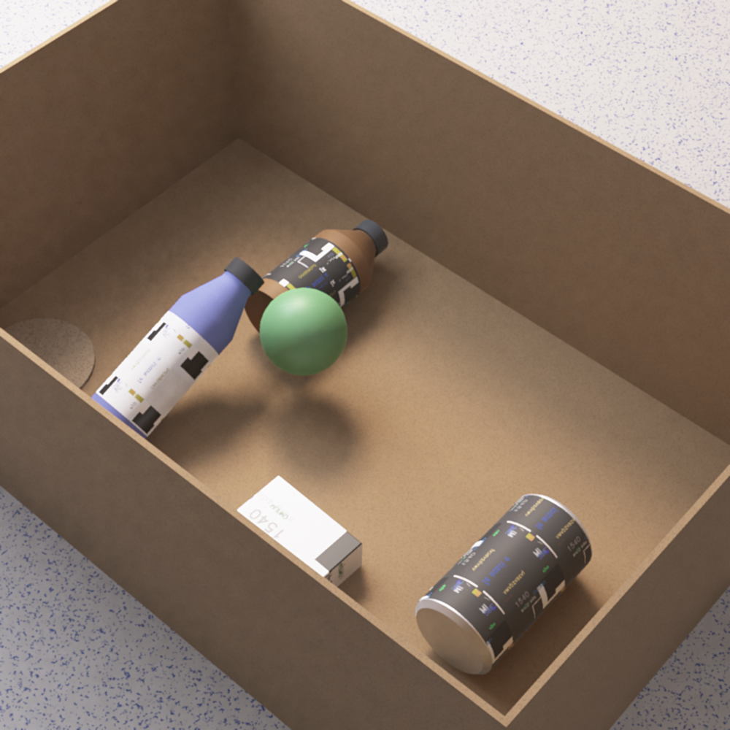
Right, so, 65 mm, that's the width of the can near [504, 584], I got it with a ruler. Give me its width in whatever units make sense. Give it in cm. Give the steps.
Actual size ≈ 6.5 cm (as stated)
Answer: 6.5 cm
